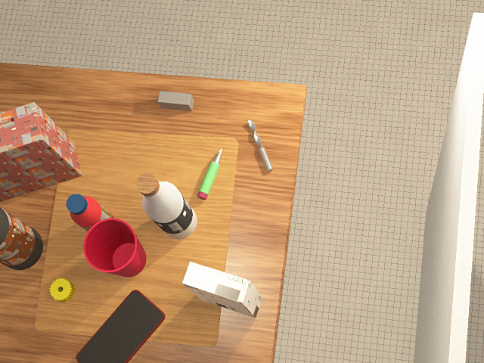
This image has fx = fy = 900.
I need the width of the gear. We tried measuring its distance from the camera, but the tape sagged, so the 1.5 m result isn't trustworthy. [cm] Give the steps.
Distance from the camera: about 147.3 cm
Endpoints: (50, 286), (74, 294)
Size in the image = sqrt((74 - 50)^2 + (294 - 286)^2) = 25 px
Actual size = distance from the camera * size in the image / focal length = 147.3 * 25 / 900 = 4.1 cm
